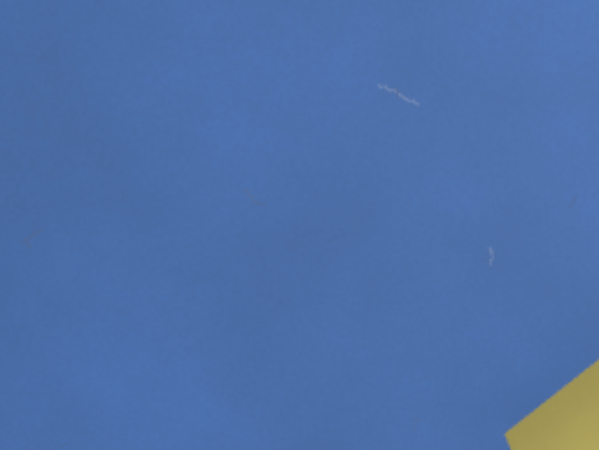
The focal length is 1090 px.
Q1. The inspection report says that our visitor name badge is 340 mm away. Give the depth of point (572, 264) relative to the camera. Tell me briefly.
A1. It's roughly 200 mm from the lens.

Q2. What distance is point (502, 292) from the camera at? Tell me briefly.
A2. Around 201 mm.

